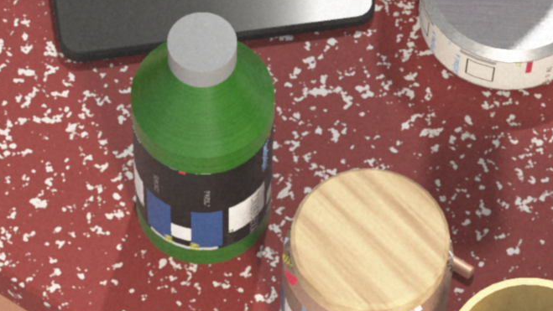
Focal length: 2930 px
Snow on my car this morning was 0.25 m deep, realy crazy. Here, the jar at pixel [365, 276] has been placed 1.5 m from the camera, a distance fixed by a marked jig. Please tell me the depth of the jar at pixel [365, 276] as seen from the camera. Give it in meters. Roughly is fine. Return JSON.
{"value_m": 1.5}
